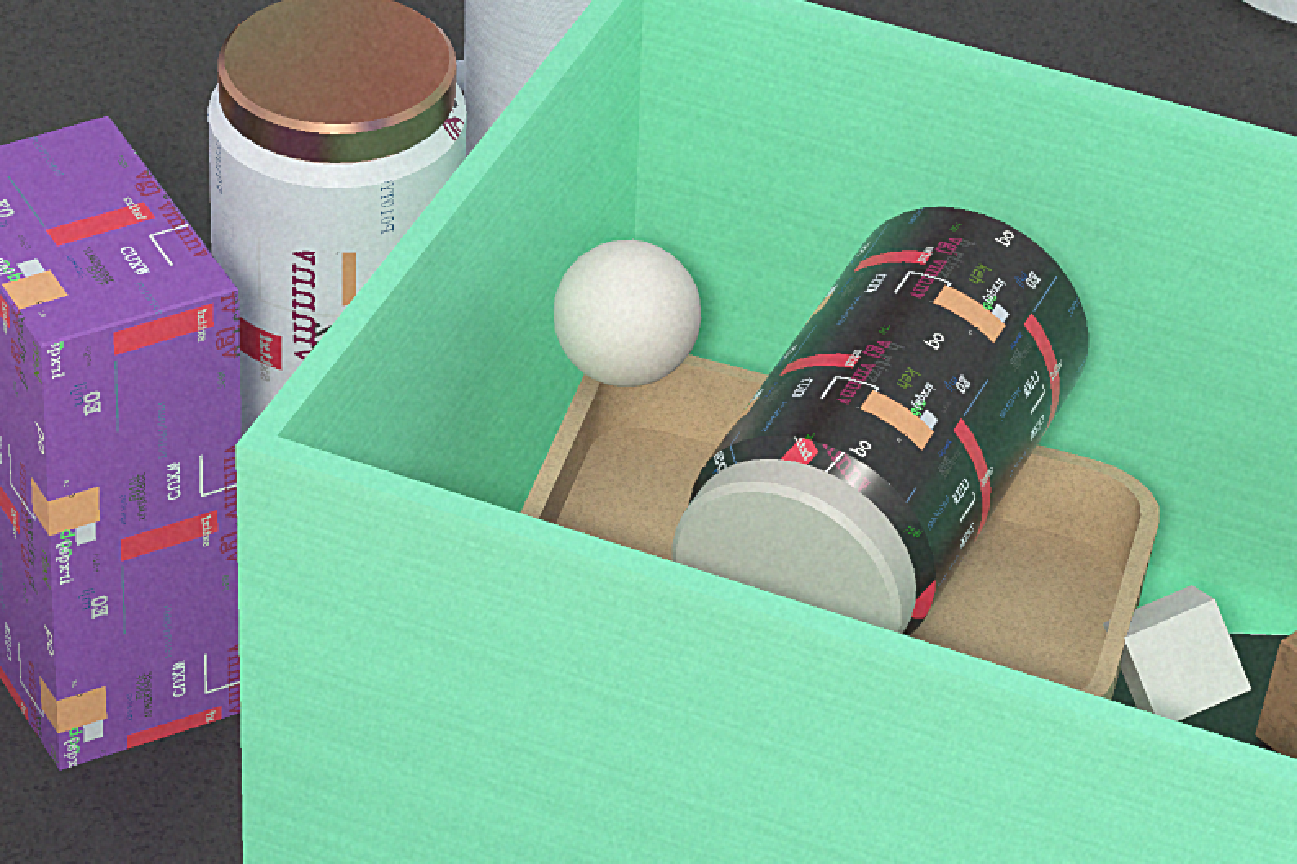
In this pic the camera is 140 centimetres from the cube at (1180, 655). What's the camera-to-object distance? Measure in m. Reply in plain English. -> The depth of the cube at (1180, 655) is 1.4 m.
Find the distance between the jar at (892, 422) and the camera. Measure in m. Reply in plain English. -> Relative to the camera, the jar at (892, 422) sits at a depth of 1.39 m.
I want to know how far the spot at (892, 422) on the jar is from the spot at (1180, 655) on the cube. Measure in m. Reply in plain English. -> Measured point to point, the spot at (892, 422) on the jar and the spot at (1180, 655) on the cube are 0.09 m apart.
